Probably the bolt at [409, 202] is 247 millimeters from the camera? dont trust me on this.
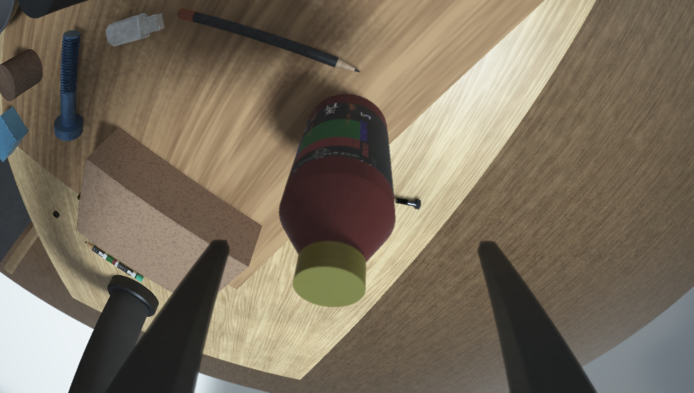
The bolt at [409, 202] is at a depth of 262 millimeters.
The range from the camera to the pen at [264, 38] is 180 millimeters.
